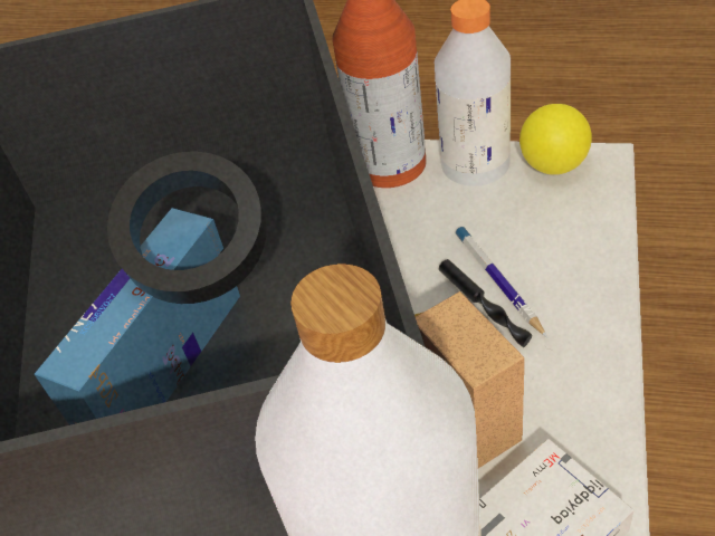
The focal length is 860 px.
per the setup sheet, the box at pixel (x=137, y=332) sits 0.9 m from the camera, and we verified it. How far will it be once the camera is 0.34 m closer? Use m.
0.56 m
